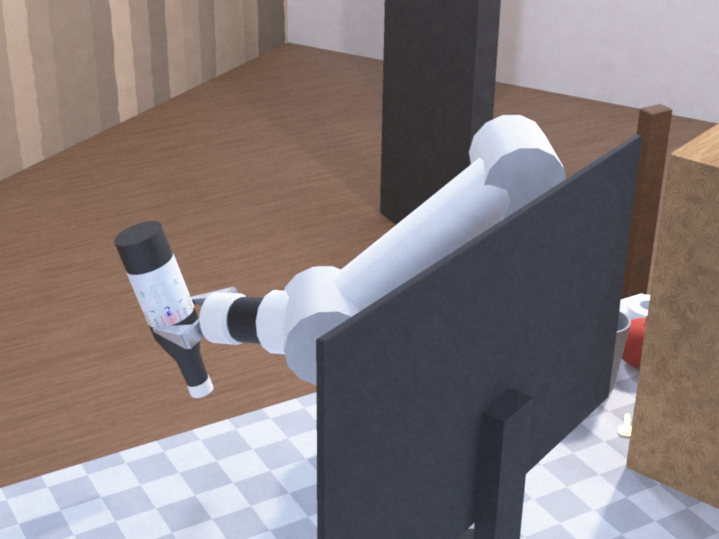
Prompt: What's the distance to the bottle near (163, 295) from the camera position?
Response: 145.8 cm

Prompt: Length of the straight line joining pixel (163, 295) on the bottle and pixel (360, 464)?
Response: 50.2 cm

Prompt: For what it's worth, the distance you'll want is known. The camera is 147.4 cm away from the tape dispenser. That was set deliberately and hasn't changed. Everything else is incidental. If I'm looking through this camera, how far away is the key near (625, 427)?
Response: 165.5 cm

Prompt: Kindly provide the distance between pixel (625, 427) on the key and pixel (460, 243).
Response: 43.2 cm

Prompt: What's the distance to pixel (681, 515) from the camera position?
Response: 150 cm

